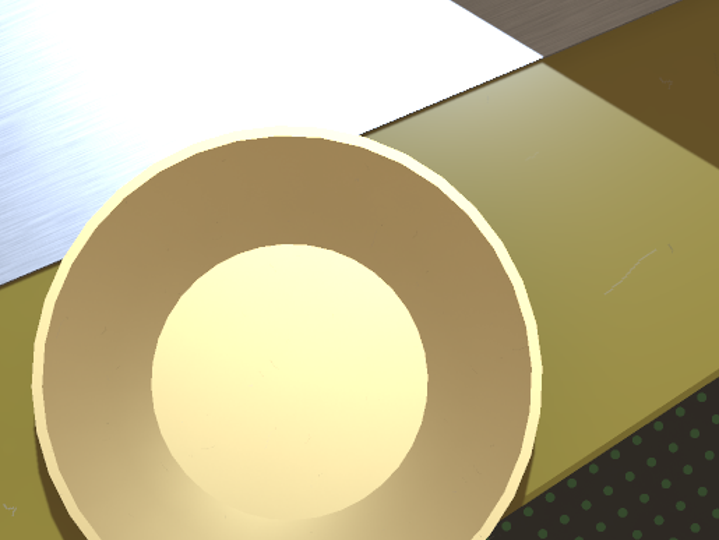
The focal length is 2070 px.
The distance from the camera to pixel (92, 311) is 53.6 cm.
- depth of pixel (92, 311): 53.6 cm
